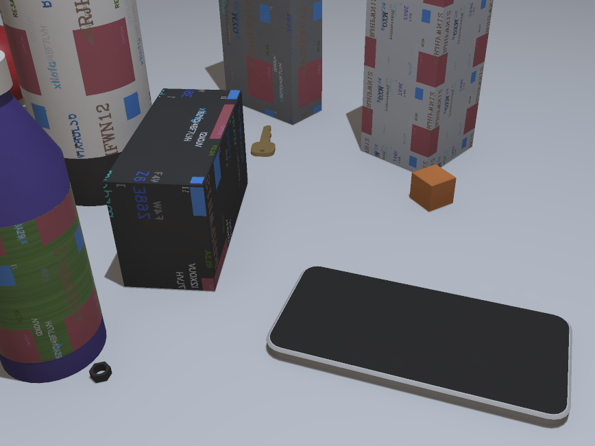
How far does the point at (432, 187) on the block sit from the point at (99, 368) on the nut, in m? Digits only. 0.25
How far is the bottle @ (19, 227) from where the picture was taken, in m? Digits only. 0.299
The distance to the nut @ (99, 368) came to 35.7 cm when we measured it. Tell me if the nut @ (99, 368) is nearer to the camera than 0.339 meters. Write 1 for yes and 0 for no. 0
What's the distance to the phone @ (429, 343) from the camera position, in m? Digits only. 0.359
